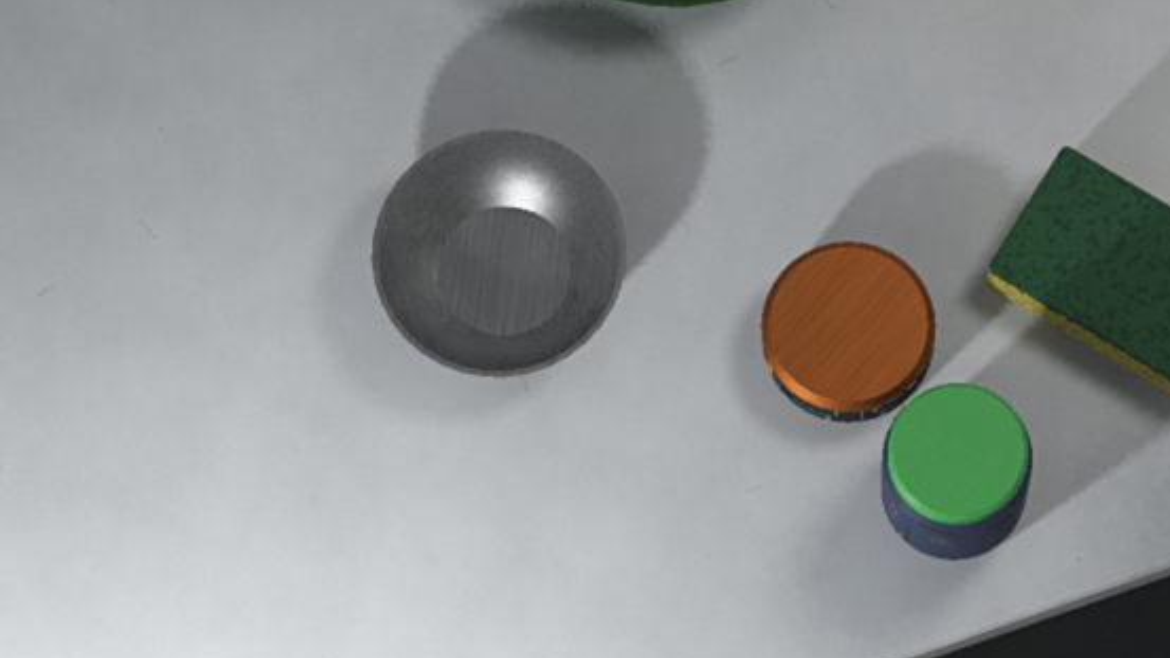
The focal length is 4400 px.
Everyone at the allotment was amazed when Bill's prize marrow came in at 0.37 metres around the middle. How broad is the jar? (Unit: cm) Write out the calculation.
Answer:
Depth ≈ 205.3 cm
Opposite edges: (883, 471), (1031, 471)
Apparent size = 1031 − 883 = 148 px
True size = depth × apparent size / focal length = 205.3 × 148 / 4400 = 6.9 cm
